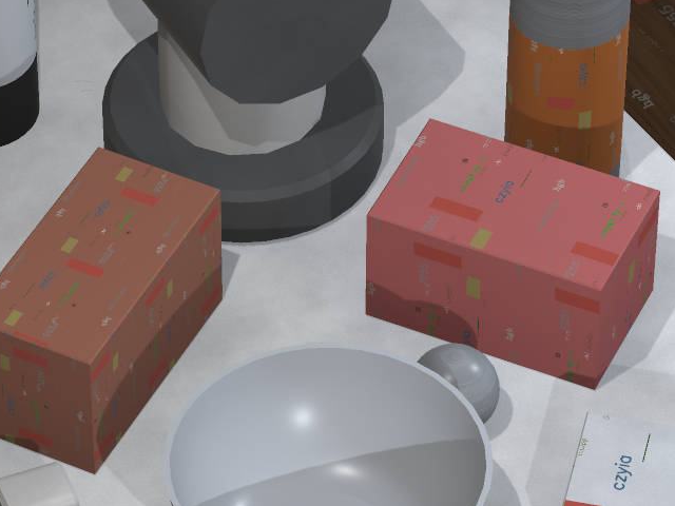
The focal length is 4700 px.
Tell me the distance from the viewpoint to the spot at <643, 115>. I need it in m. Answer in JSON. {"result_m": 3.48}
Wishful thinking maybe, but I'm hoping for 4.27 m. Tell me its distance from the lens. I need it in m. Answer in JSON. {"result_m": 3.48}
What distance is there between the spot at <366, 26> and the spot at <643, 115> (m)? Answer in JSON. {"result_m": 1.26}
